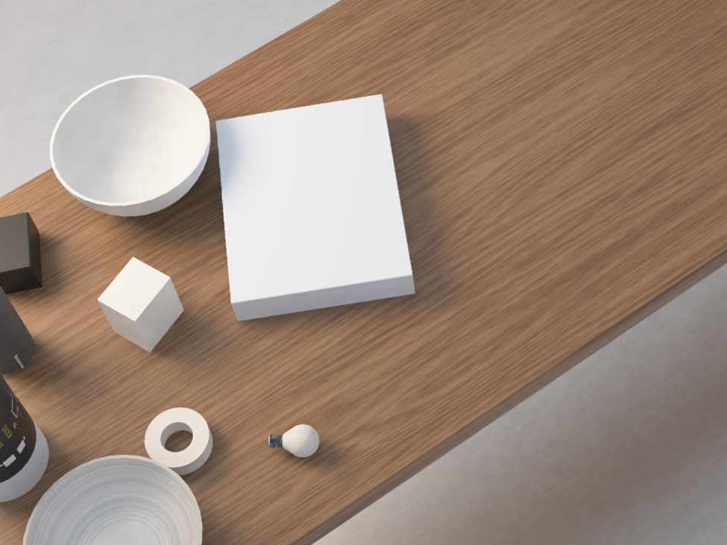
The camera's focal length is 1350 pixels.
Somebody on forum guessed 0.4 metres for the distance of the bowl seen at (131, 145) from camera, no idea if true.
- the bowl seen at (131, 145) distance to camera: 1.49 metres
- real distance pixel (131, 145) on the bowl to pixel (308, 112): 0.2 metres
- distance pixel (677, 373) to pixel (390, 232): 0.8 metres
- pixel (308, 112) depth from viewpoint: 1.45 metres
